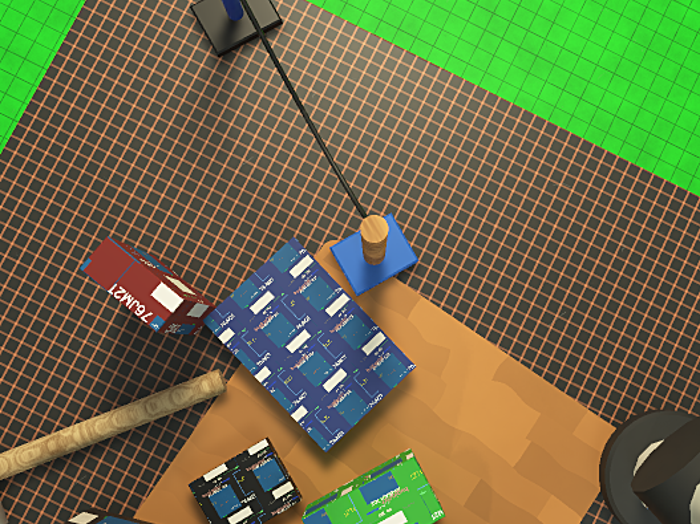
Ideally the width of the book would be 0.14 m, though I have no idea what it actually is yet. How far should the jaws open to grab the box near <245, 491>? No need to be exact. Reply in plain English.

My estimate is 0.09 m.

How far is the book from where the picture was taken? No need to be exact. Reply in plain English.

0.98 m from the camera.

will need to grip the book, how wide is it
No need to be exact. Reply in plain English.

It measures about 0.12 m.

